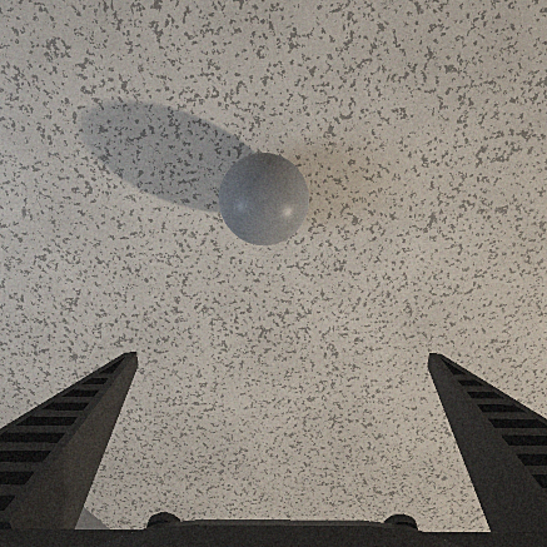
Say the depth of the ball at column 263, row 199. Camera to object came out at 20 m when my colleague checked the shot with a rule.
About 0.189 m, going by the photo. Is 20 m a typo?
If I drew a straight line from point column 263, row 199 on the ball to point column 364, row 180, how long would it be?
~0.067 m
